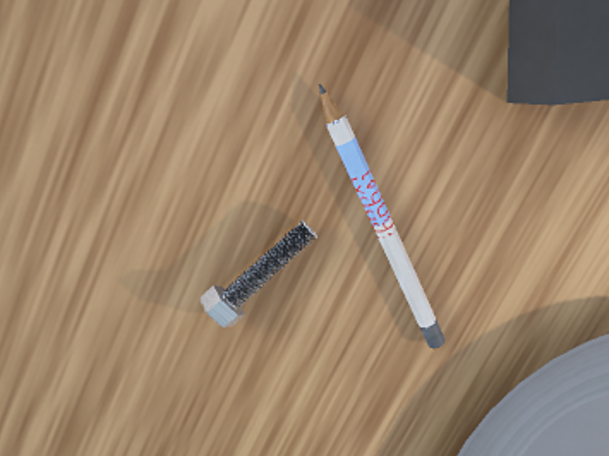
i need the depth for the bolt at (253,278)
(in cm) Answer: 25.9
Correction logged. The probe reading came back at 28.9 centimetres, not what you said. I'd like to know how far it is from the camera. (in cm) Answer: 28.9
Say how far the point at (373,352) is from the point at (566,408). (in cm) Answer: 14.7
